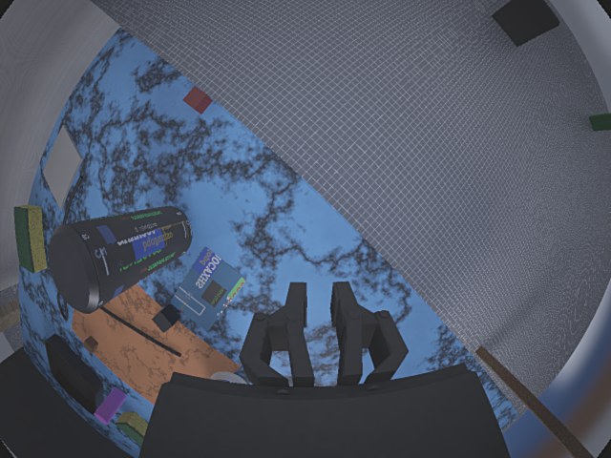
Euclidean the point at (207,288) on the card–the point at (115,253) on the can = 130mm
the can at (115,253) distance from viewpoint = 98mm
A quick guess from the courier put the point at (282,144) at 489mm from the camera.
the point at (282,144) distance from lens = 829mm
